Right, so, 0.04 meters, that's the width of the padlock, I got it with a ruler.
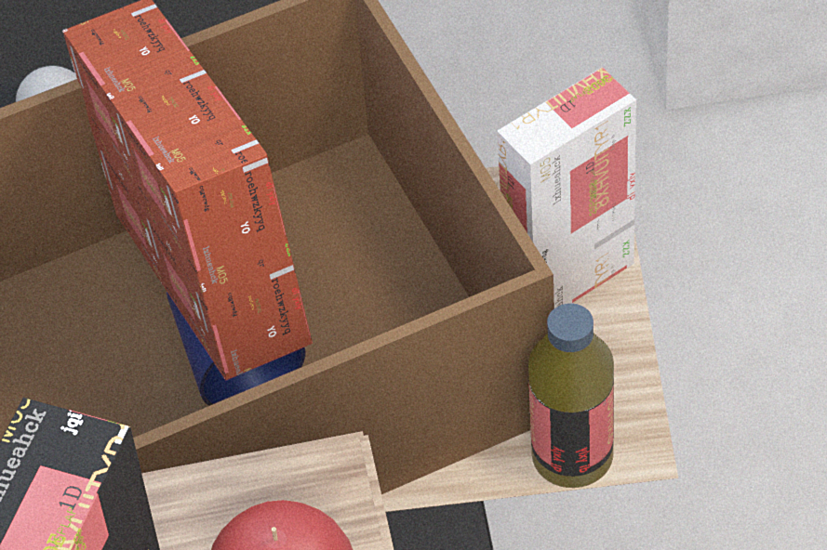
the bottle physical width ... 0.06 meters
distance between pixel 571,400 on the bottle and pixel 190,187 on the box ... 0.29 meters
